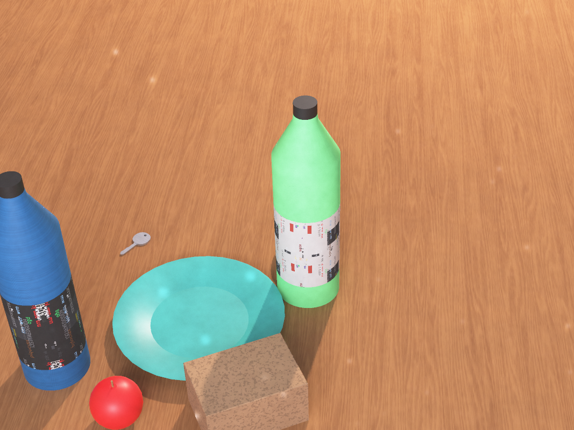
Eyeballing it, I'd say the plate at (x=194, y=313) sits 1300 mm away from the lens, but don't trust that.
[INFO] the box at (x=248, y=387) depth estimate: 1165 mm
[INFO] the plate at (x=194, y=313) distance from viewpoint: 1355 mm
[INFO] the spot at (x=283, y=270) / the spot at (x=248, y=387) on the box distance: 220 mm
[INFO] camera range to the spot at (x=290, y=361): 1195 mm
